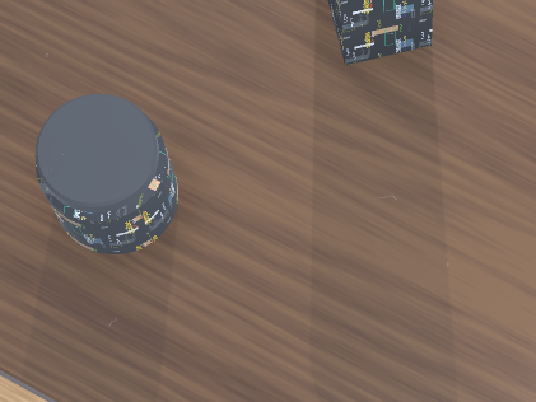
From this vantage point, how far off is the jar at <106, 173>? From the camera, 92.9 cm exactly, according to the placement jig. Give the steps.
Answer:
Distance from the camera = 92.9 cm (your figure)
There's nothing to calculate: the depth is 92.9 cm.
